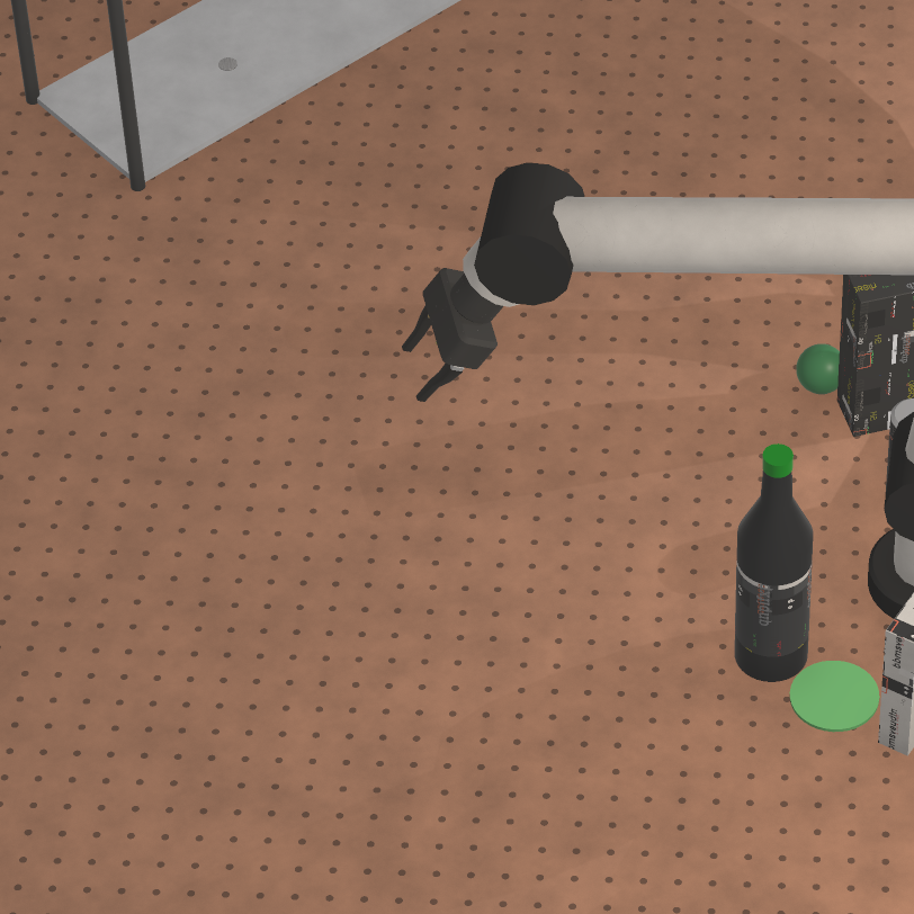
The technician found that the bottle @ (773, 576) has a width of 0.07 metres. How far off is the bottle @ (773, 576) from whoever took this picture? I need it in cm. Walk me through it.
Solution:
Physical size = 7.0 cm (as stated)
Opposite edges: (736, 561), (810, 563)
Size in the image = √((810 - 736)² + (563 - 561)²) = 74 px
Focal length ≈ 4010 px
Depth = focal length × physical size / size in the image = 4010 × 7.0 / 74 = 379.3 cm
